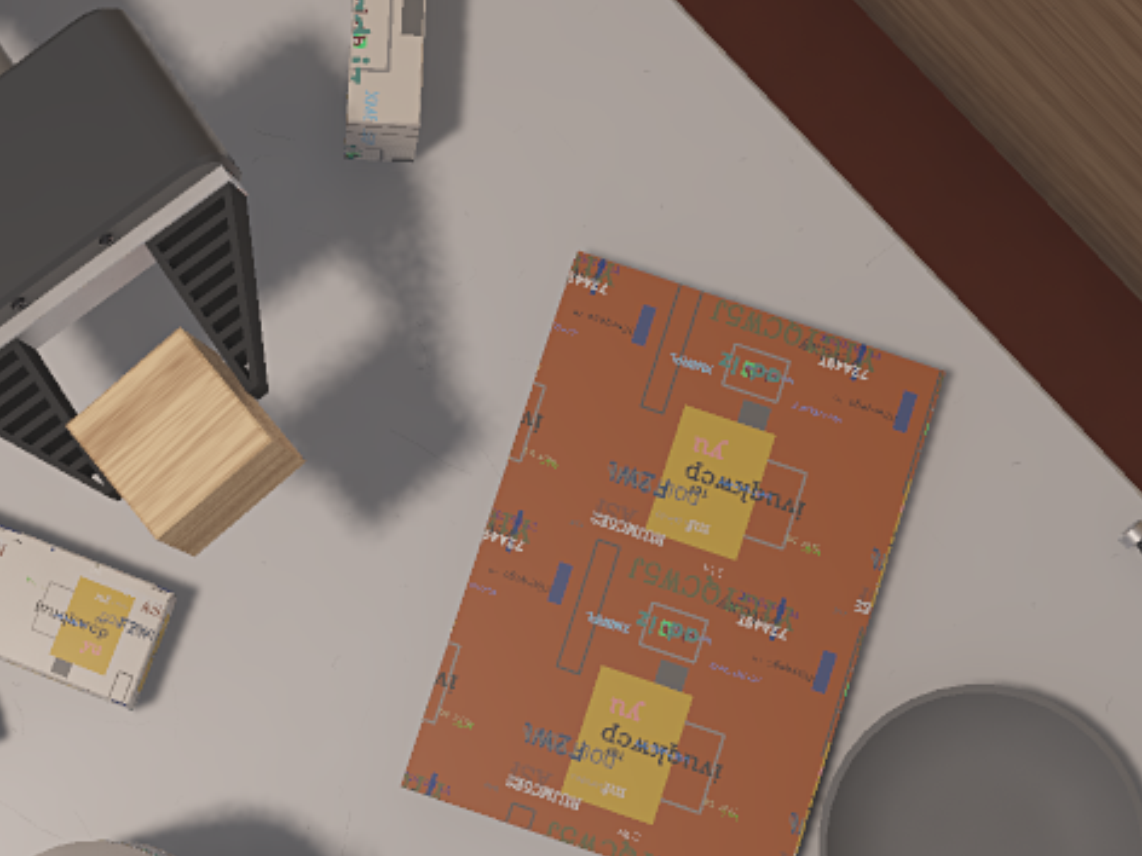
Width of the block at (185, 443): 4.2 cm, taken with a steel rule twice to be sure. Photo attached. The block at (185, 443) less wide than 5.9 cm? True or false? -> True.
